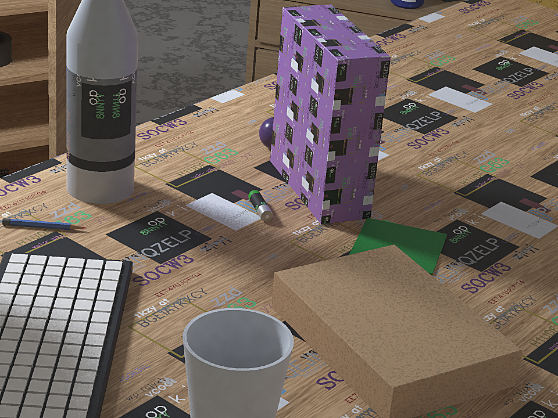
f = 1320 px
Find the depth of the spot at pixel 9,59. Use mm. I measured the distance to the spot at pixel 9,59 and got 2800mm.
2800mm.
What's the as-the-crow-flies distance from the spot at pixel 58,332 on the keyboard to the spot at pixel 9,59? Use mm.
Approx. 1695mm.
